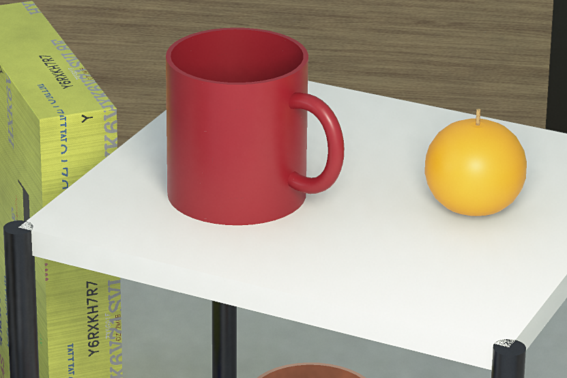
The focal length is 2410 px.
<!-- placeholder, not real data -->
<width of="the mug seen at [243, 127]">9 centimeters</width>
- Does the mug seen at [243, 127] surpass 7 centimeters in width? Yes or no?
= yes
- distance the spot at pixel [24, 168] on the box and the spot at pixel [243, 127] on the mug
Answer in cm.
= 25
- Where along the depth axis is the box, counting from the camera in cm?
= 165
